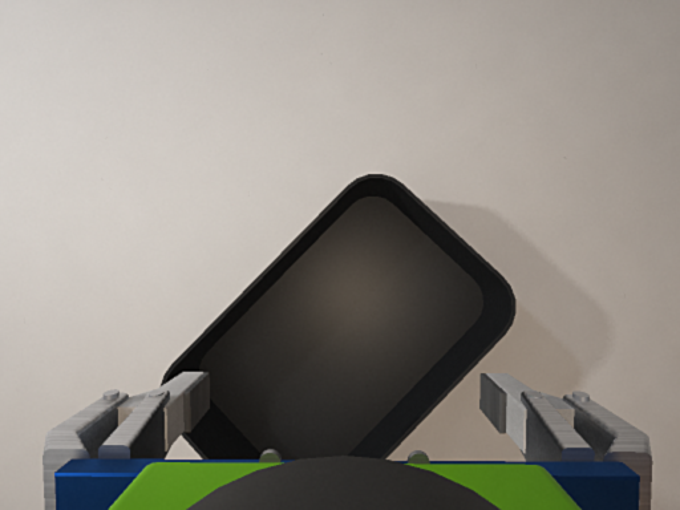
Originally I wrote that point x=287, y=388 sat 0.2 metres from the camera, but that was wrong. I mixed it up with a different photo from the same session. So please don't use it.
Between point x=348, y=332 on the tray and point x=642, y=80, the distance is 0.278 metres.
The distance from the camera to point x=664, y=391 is 0.225 metres.
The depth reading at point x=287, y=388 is 0.235 metres.
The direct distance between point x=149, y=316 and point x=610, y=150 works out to 0.353 metres.
